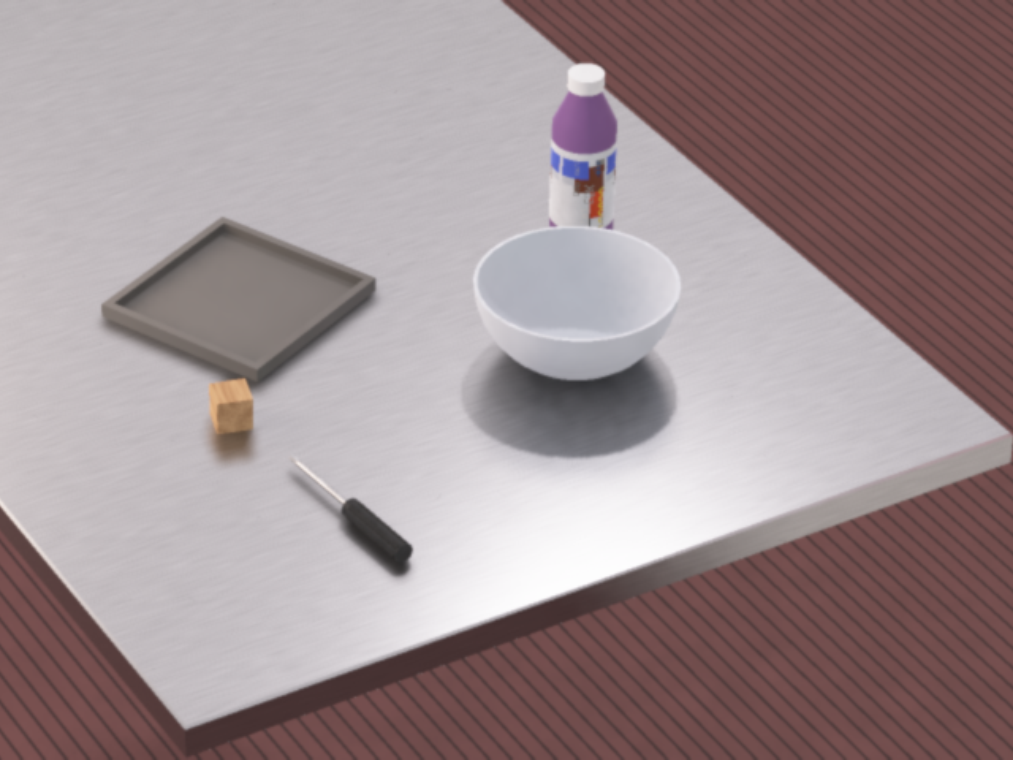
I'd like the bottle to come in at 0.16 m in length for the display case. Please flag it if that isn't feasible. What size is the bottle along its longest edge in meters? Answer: 0.14 m
